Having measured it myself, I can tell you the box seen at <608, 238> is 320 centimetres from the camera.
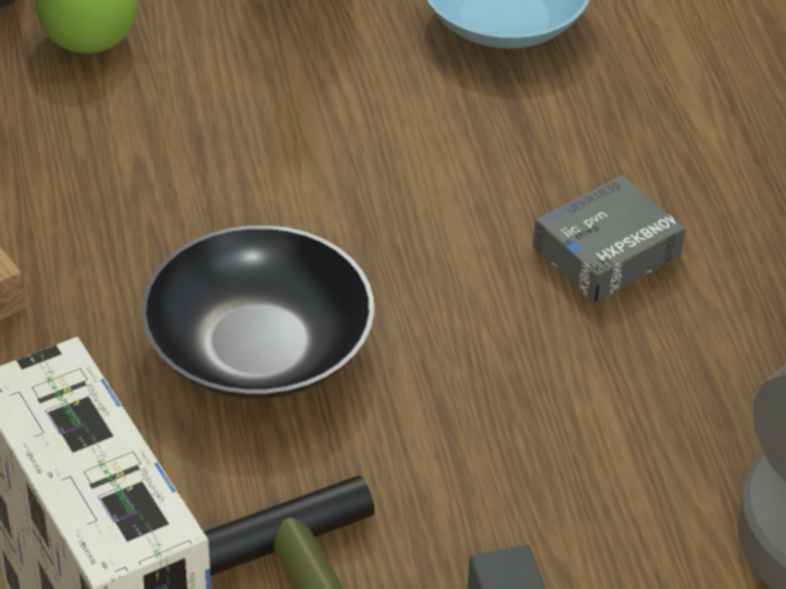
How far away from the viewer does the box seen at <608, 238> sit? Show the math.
Distance from the camera: about 320.0 cm (your figure)
No estimate is needed, so the answer is 320.0 cm.
